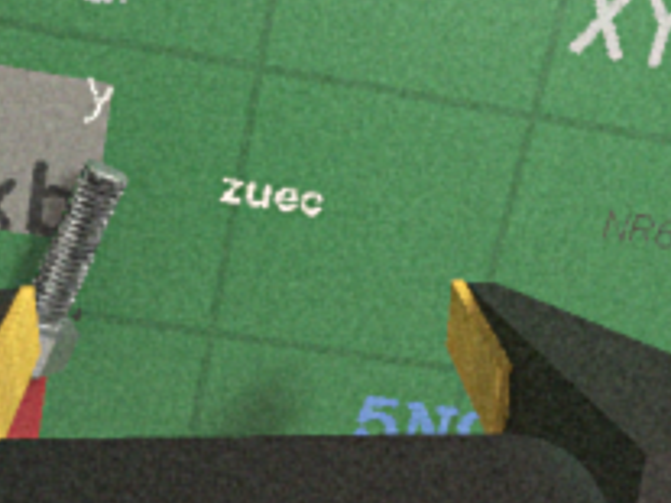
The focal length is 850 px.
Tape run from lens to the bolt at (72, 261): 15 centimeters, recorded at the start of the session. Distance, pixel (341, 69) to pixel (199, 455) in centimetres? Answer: I get 10.9 centimeters.
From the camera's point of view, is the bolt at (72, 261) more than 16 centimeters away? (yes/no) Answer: No
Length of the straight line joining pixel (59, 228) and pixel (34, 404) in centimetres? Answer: I get 4.1 centimeters.
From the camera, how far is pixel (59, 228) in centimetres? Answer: The camera is 14.9 centimeters from pixel (59, 228).
